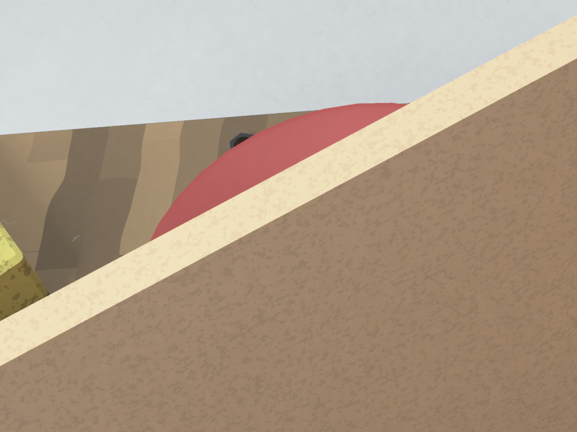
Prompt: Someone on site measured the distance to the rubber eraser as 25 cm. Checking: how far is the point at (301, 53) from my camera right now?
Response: ~170.8 cm

